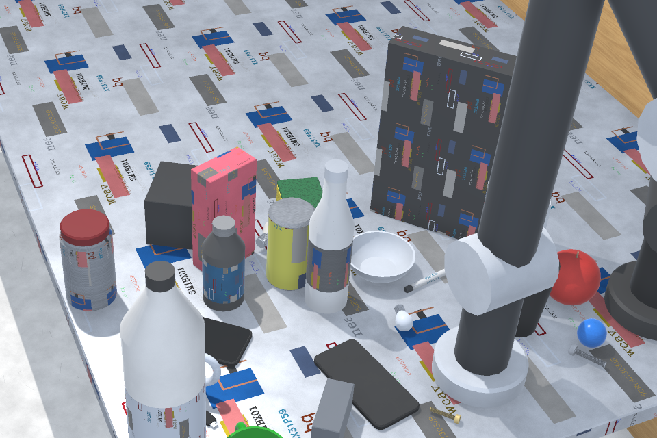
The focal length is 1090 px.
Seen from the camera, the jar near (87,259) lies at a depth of 142 cm.
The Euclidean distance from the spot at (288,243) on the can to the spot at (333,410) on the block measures 27 cm.
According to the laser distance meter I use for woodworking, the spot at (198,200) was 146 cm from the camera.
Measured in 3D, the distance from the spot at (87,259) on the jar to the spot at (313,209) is 30 cm.
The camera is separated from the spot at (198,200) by 146 cm.
